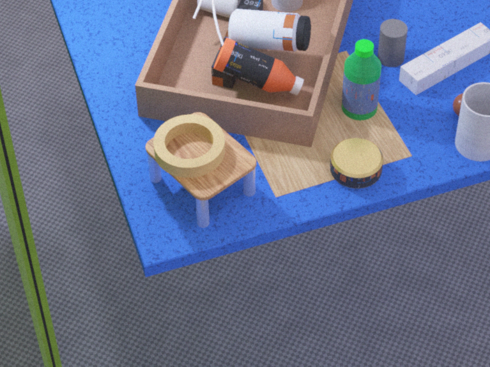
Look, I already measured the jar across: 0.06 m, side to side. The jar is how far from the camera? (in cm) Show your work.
Physical span = 6.0 cm (your figure)
Edges: (268, 49), (271, 12)
Span in pixels = sqrt((271 - 268)^2 + (49 - 12)^2) = 37 px
Focal length ≈ 1220 px
Depth = focal length * physical span / span in pixels = 1220 * 6.0 / 37 = 197.8 cm
